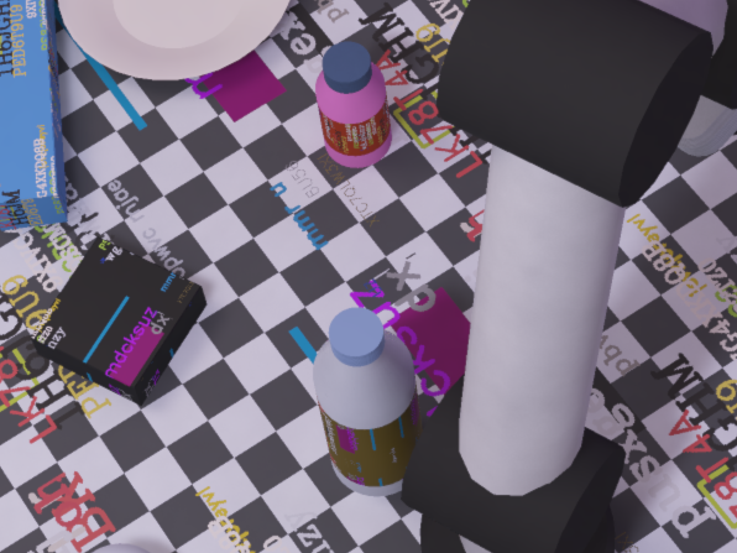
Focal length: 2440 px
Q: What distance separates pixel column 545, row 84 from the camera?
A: 105.4 centimeters
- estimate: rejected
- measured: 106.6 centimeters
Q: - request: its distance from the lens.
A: 106.6 centimeters
